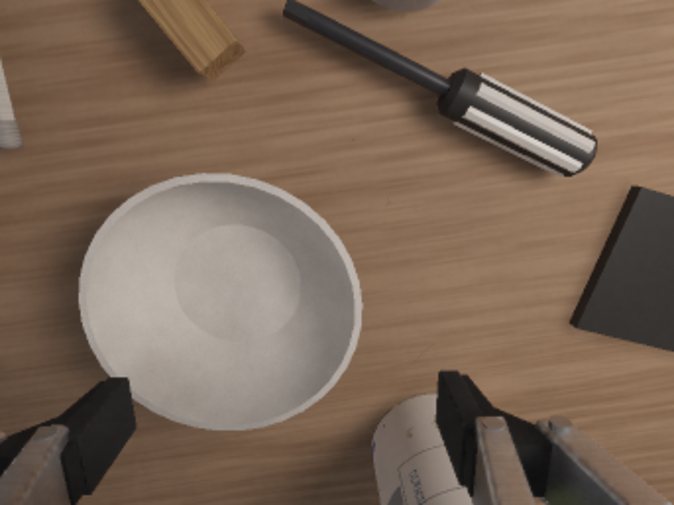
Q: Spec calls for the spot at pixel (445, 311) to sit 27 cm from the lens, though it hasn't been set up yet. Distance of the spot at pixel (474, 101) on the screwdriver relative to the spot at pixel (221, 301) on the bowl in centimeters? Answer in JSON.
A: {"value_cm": 15}
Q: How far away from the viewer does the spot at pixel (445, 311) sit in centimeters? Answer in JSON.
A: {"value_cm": 22}
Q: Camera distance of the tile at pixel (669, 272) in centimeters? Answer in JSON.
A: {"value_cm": 21}
